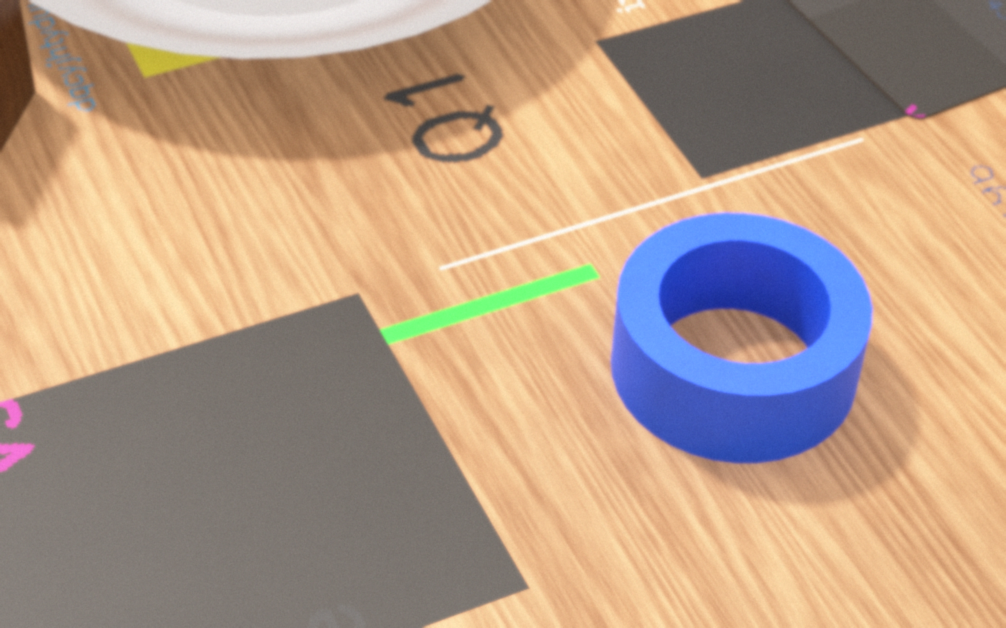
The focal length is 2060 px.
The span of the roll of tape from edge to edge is 4.6 cm.
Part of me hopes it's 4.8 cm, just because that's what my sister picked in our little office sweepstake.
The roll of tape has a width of 4.6 cm.
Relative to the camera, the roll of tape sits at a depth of 36.5 cm.
